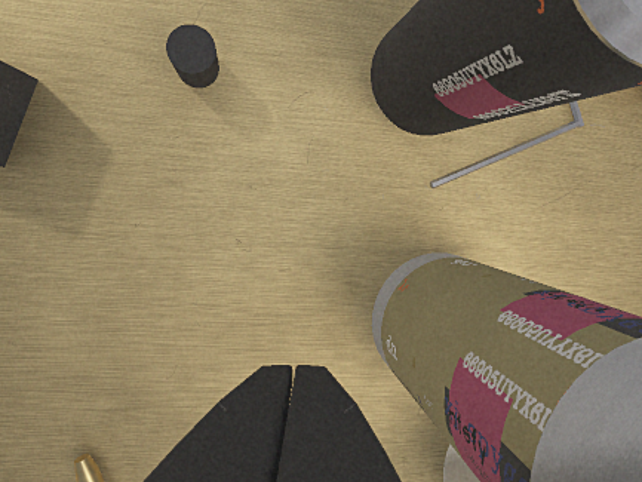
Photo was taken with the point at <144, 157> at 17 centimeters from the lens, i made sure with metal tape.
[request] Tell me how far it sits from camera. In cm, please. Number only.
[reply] 17
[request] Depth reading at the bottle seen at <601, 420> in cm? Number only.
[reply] 7.9
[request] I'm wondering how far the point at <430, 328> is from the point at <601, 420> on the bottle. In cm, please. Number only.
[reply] 6.4
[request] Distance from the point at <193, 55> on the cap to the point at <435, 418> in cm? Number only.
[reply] 13.3
